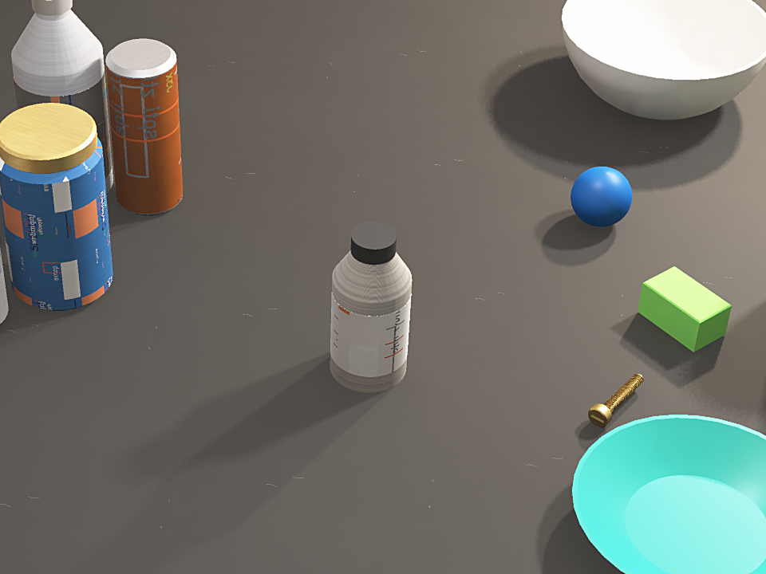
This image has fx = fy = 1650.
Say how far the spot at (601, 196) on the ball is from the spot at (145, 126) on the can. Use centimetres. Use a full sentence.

Measured point to point, the spot at (601, 196) on the ball and the spot at (145, 126) on the can are 35 cm apart.

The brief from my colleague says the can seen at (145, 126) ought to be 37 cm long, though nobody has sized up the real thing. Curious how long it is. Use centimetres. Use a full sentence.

Along its longest axis, the can seen at (145, 126) measures 14 cm.

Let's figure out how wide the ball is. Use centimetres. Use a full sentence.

The true width of the ball is 5 cm.

